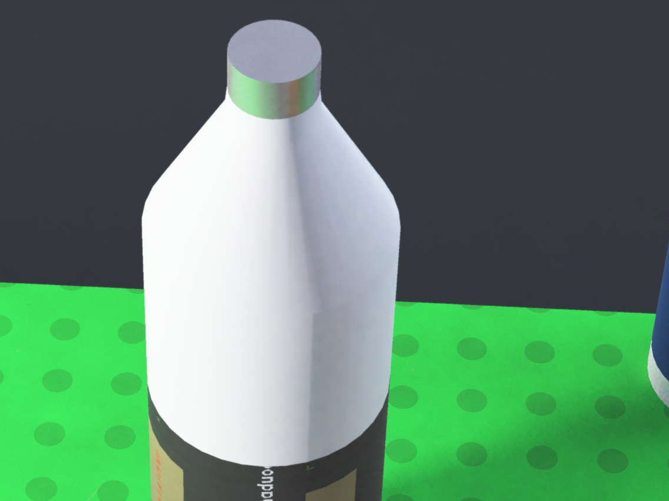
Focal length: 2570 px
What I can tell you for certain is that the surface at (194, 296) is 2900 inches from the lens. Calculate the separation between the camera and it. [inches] 2900 inches can't be right. It looks like about 33.4 inches.
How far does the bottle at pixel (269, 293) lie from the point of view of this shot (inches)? 33.1 inches
